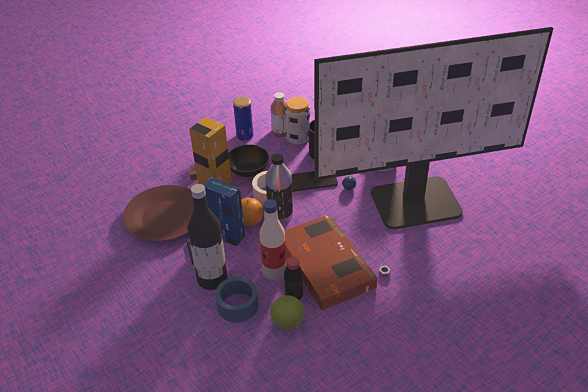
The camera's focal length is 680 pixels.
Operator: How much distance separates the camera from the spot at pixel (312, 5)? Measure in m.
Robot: About 2.75 meters
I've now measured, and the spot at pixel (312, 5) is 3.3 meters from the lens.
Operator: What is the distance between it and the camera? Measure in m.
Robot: 3.3 meters
